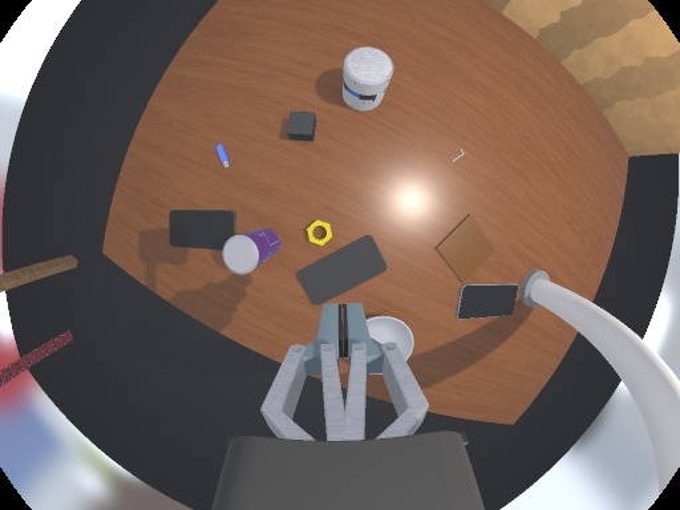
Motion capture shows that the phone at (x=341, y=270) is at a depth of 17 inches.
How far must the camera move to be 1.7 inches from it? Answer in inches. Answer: 15.3 inches
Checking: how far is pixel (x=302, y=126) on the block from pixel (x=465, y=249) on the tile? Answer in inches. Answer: about 14.2 inches
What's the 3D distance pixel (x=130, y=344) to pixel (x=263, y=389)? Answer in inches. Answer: about 40.7 inches
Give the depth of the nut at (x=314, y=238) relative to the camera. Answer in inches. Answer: about 16.1 inches
